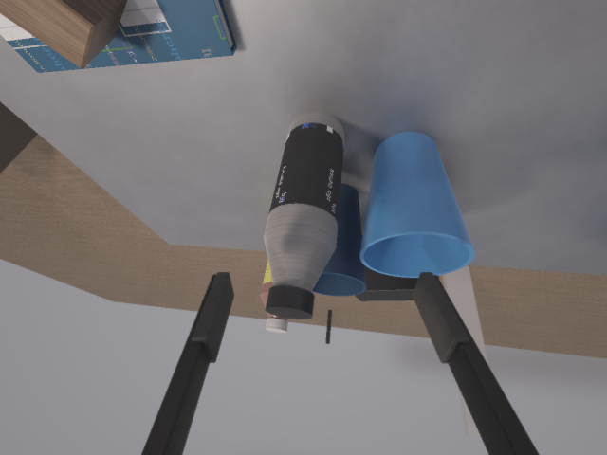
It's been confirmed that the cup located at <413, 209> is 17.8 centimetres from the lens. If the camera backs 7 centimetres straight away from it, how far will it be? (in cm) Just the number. 24.8
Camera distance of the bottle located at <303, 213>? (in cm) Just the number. 17.1
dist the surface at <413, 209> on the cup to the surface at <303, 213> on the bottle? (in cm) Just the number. 7.4
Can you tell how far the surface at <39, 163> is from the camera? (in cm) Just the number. 148
